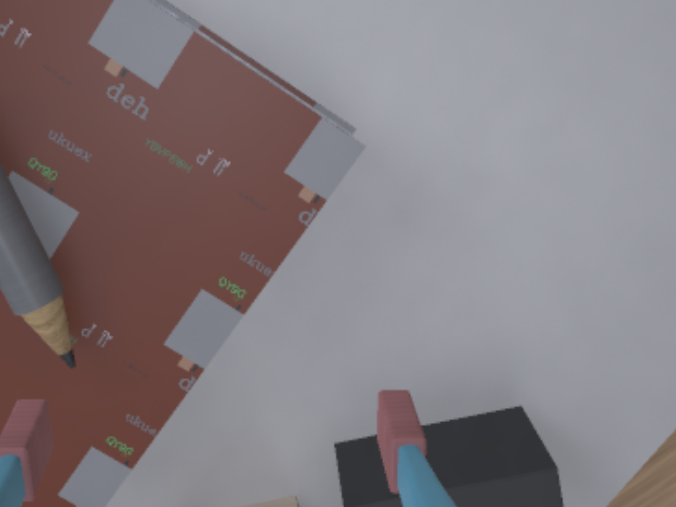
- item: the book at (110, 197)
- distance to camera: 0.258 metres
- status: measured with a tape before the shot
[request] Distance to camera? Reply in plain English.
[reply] Depth: 0.258 metres.
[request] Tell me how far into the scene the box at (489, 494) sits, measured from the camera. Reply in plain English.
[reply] It's 0.291 metres away.
